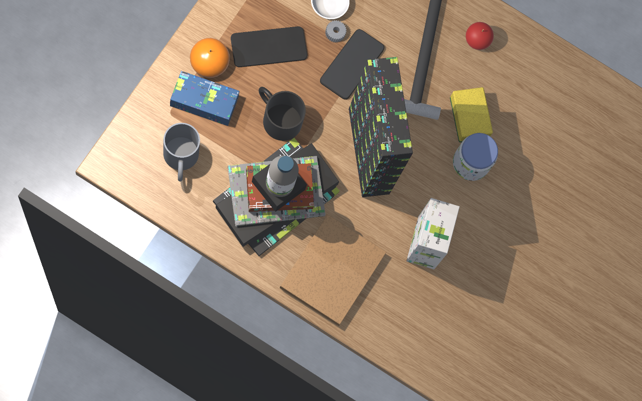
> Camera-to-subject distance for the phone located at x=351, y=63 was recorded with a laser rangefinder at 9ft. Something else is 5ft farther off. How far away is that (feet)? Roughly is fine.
14
